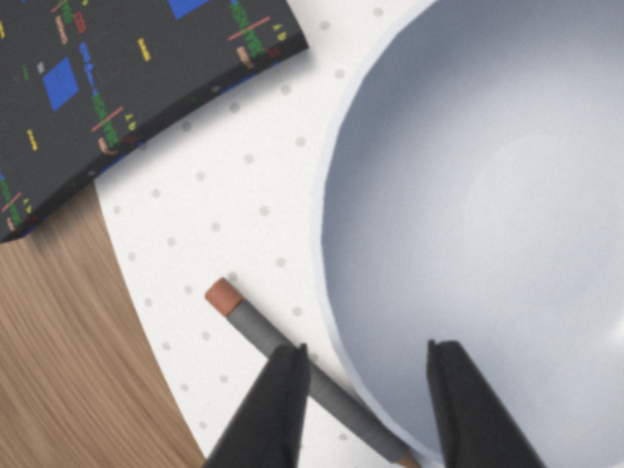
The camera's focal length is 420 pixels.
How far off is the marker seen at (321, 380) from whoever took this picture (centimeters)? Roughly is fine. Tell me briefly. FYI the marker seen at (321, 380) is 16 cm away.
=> Depth: 16 cm.
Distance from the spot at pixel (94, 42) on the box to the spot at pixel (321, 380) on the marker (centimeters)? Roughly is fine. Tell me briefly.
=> It comes to 16 cm.
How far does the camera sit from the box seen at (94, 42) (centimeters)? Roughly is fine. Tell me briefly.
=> That's 14 cm.
